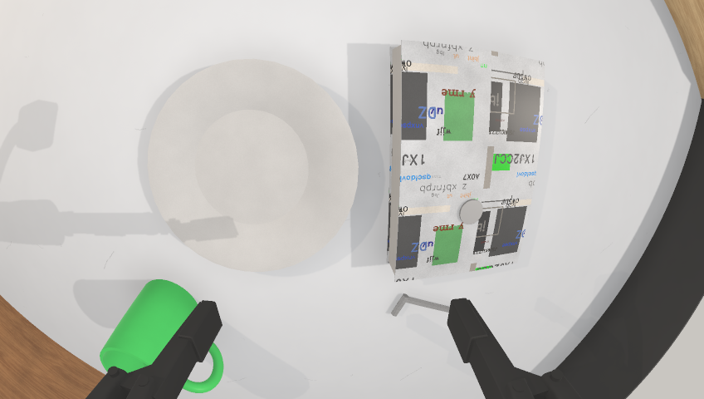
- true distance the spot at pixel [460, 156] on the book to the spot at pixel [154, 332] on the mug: 26.5 cm
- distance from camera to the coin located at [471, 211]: 20.7 cm
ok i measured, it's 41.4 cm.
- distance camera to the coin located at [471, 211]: 41.4 cm
